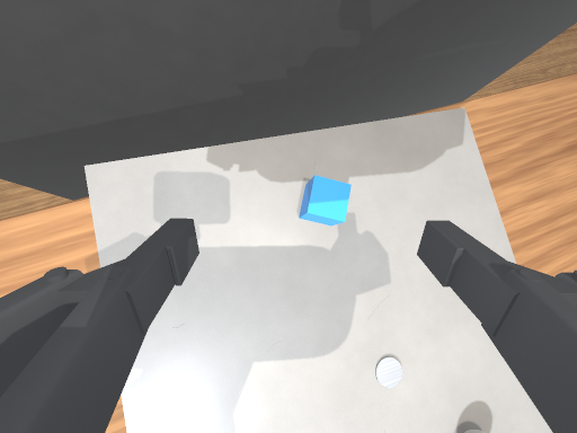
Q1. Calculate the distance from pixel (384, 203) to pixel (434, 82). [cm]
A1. 104.4

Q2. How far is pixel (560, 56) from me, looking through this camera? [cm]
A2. 152.8

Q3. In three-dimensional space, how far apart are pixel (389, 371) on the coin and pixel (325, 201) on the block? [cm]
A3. 13.4

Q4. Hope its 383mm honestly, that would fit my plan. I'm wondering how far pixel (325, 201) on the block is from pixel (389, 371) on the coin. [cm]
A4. 13.4

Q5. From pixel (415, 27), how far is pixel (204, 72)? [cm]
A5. 52.8

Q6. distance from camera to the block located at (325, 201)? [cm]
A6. 16.3

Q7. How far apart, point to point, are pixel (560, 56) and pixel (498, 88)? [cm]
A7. 57.4

